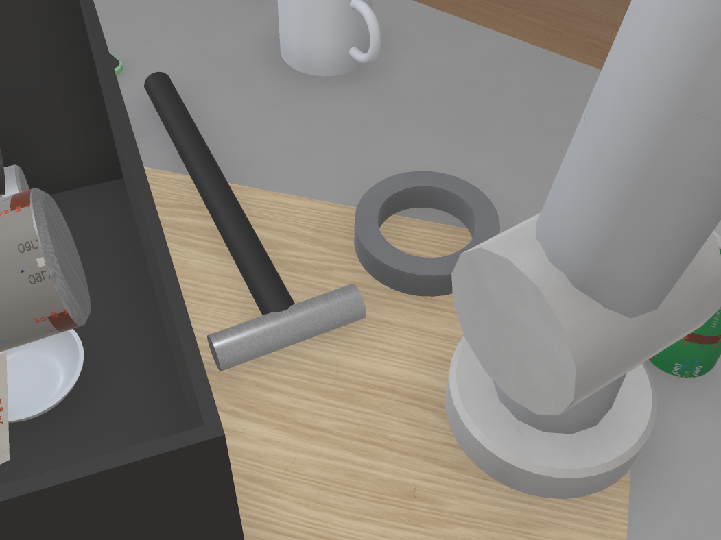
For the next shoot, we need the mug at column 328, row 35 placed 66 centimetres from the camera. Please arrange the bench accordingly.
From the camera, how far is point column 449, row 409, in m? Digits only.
0.573
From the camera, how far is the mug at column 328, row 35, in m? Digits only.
0.795
